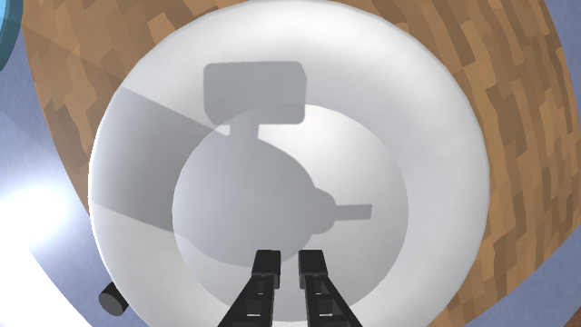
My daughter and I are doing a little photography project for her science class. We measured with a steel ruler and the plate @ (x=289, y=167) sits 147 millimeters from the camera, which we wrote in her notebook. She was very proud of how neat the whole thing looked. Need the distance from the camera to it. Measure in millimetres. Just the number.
147
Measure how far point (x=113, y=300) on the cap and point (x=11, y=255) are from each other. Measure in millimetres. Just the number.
1638
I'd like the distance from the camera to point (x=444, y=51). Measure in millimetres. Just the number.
140
